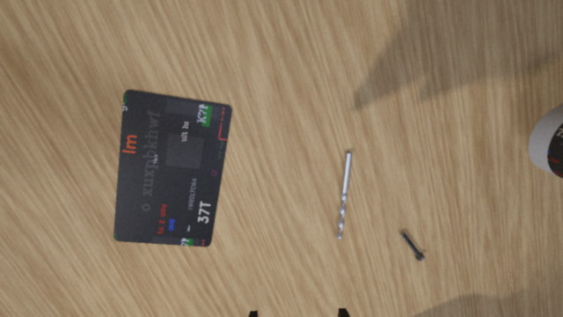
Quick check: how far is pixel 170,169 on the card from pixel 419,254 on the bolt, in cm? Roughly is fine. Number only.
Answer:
17
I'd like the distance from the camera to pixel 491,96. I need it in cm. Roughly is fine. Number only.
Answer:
23
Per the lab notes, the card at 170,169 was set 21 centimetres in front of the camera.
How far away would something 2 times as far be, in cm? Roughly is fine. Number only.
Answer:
42
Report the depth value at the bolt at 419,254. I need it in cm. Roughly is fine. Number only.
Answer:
26
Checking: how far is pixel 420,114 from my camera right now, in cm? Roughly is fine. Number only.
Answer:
23
